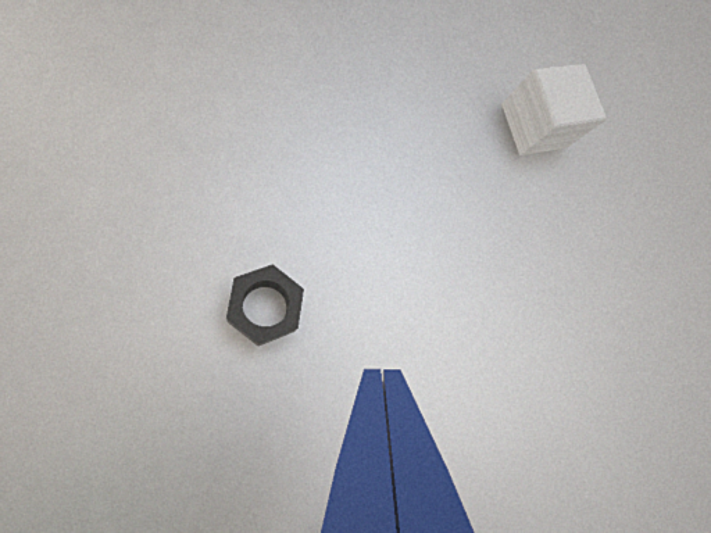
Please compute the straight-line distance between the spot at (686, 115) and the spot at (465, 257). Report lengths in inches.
8.2 in
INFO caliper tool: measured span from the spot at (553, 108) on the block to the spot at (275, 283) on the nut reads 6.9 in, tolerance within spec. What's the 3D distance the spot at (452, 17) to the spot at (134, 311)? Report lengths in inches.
10.1 in
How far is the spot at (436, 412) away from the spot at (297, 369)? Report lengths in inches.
2.9 in
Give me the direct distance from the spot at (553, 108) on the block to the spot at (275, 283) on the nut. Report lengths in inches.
6.9 in
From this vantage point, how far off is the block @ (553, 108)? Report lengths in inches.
9.7 in
